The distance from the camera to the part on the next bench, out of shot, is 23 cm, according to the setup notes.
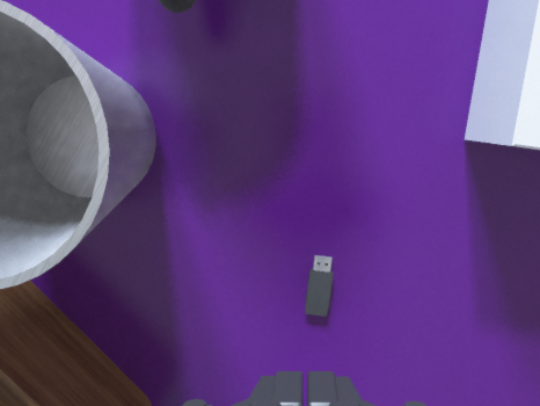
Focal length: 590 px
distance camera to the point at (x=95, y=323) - 28 cm
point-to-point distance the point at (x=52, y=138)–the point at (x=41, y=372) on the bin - 10 cm
